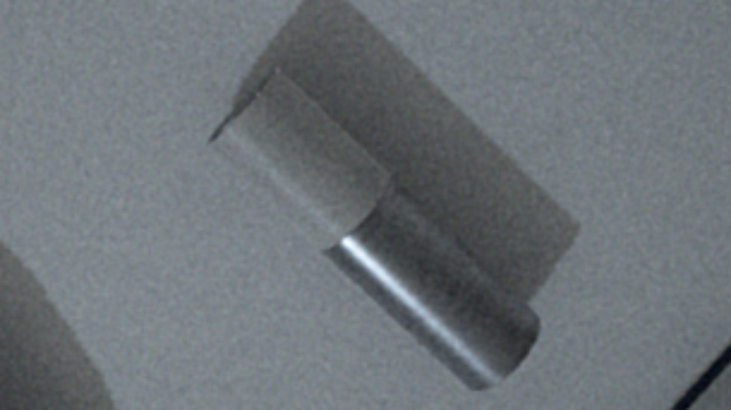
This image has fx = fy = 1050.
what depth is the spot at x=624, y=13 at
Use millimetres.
188 millimetres
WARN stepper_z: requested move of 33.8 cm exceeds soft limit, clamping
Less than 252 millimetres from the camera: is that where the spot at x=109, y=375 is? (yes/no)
Yes
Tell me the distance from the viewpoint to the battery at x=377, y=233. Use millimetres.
178 millimetres
